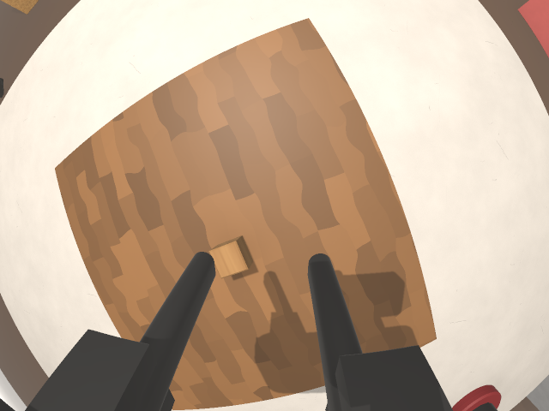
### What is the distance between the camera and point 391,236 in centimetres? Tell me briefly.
Looks like 20cm.

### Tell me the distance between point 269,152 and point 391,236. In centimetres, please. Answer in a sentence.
I get 13cm.

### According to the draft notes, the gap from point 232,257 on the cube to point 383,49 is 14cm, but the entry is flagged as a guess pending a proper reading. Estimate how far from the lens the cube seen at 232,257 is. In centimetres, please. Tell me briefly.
19cm.

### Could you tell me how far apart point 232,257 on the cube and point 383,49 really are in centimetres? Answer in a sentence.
That's roughly 23cm.

